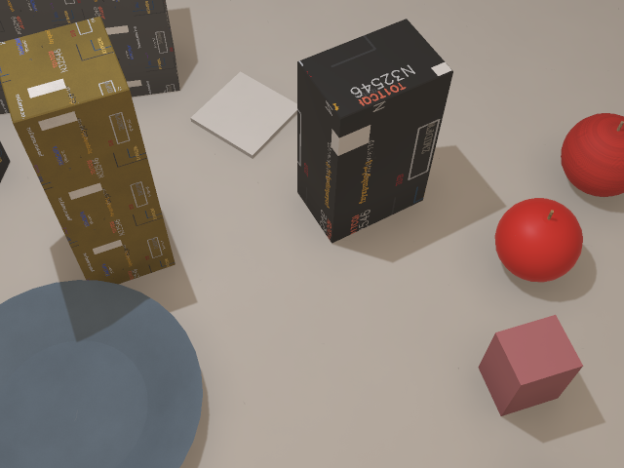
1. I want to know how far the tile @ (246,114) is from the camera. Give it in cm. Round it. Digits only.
75
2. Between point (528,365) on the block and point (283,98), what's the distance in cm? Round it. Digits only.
35
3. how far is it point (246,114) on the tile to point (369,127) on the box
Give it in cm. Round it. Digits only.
21
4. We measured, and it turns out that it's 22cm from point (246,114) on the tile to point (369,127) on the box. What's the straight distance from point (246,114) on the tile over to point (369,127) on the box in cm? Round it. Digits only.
22
